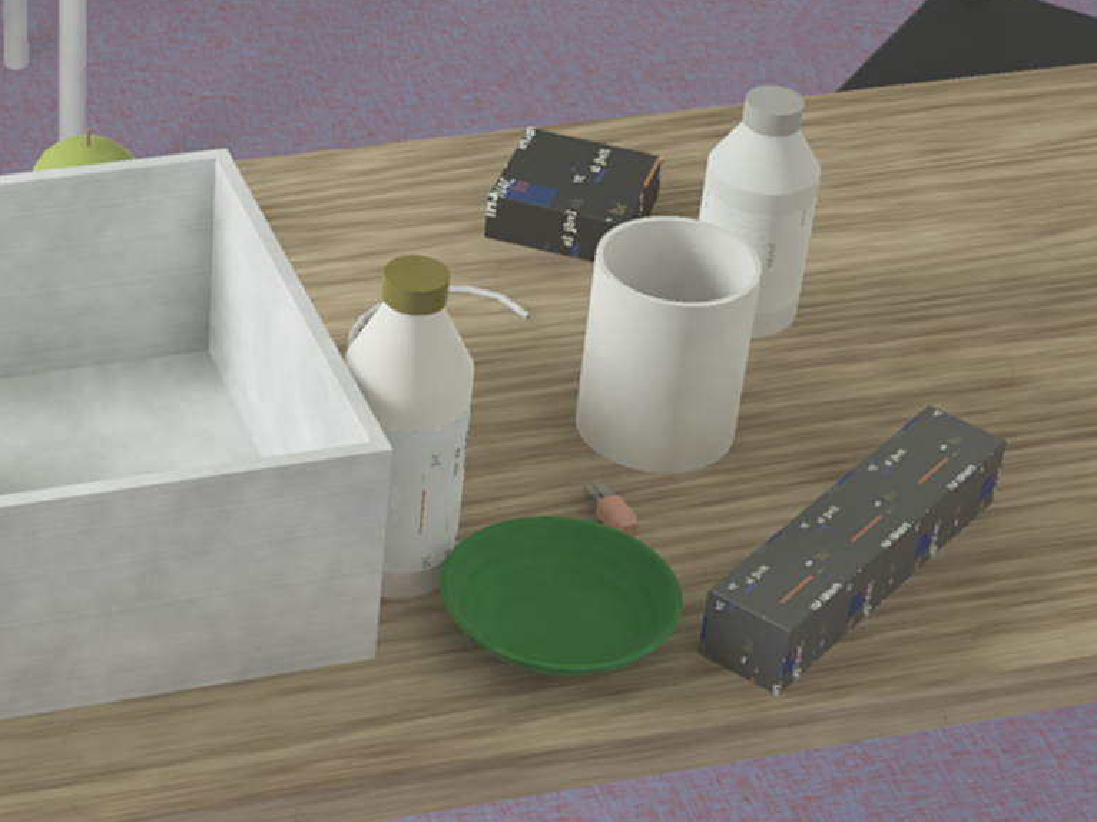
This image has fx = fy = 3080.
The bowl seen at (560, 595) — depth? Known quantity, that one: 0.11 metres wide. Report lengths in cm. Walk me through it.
Physical span: about 11.0 cm (as stated)
Edges: (441, 595), (680, 595)
Span in pixels = 680 - 441 = 239 px
Depth = focal length * physical span / span in pixels = 3080 * 11.0 / 239 = 141.8 cm
